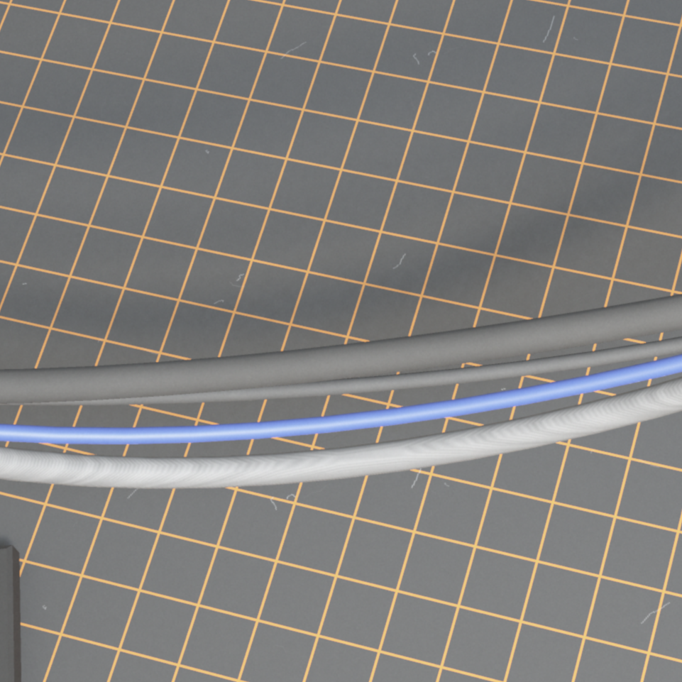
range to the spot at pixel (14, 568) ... 87.7 cm
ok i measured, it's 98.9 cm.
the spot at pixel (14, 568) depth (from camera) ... 98.9 cm
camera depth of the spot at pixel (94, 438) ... 75.5 cm
